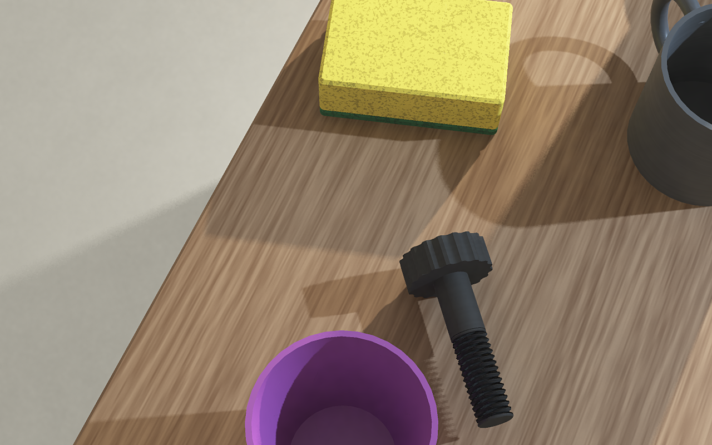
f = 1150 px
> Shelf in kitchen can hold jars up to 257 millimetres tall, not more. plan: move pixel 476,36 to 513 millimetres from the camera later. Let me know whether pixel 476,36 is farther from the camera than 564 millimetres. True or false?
True.
